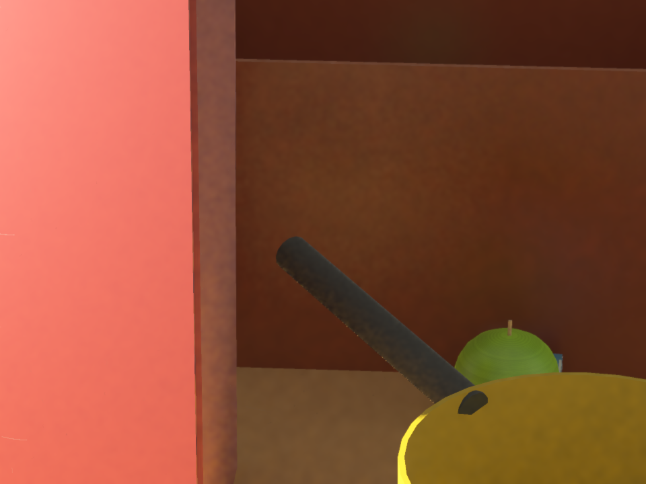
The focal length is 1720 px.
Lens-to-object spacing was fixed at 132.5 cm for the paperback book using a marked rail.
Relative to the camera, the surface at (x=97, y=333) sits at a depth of 85.9 cm.
